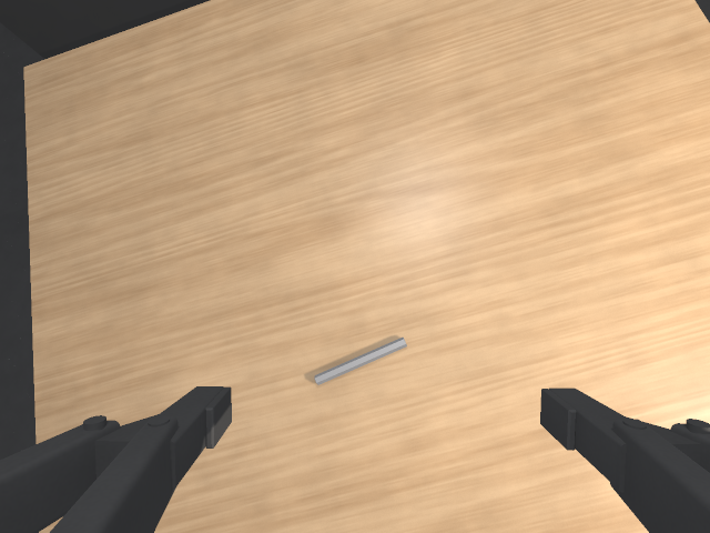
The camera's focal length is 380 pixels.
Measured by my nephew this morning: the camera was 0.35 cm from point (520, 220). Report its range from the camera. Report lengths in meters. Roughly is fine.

I think there's been a mix-up: it looks like 0.35 meters, not 0.35 cm.

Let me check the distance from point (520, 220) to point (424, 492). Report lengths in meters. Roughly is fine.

About 0.24 meters, straight-line.

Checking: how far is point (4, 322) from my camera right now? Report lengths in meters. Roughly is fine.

Roughly 1.16 meters.

